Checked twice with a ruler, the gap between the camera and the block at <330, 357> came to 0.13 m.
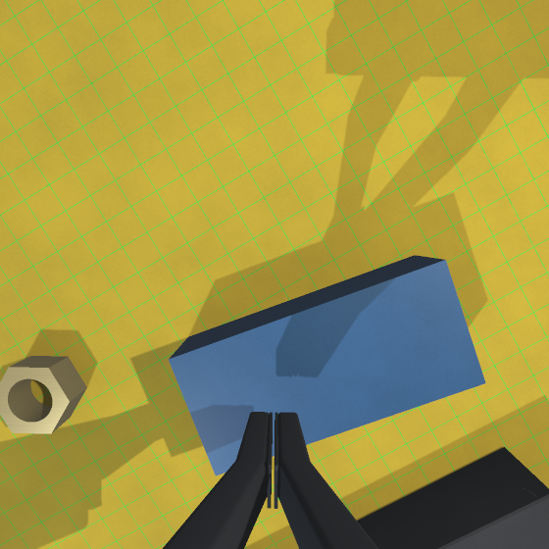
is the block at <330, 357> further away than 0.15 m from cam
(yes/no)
no
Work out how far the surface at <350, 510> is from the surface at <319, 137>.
0.16 m
